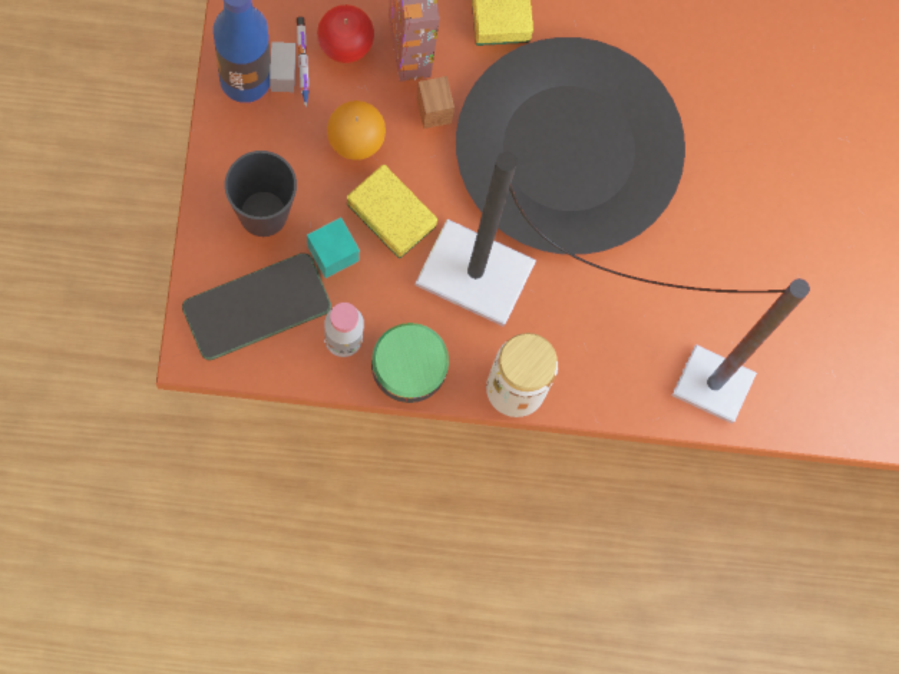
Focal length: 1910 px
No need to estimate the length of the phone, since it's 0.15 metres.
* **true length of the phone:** 0.15 metres
